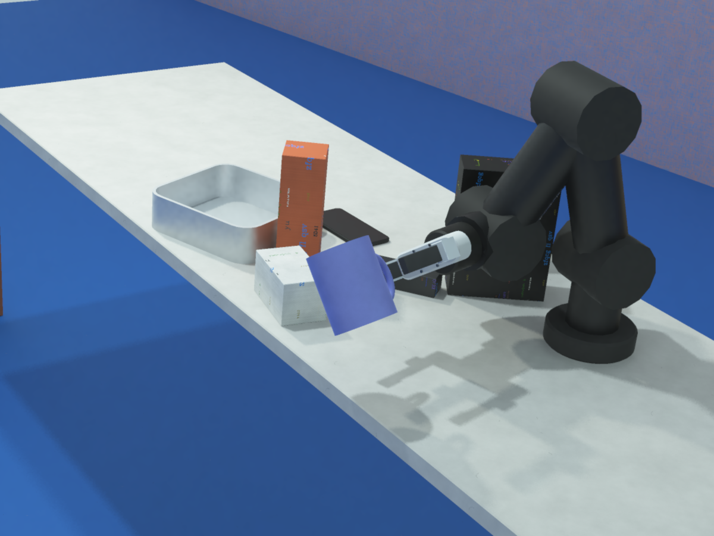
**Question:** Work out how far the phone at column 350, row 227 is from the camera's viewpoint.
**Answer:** The phone at column 350, row 227 sits about 2.38m away.

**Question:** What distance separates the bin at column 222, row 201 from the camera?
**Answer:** The camera is 2.44m from the bin at column 222, row 201.

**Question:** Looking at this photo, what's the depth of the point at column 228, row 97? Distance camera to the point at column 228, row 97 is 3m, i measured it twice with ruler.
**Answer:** Based on your figure, 3m.

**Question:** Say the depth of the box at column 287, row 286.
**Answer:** Depth: 2.02m.

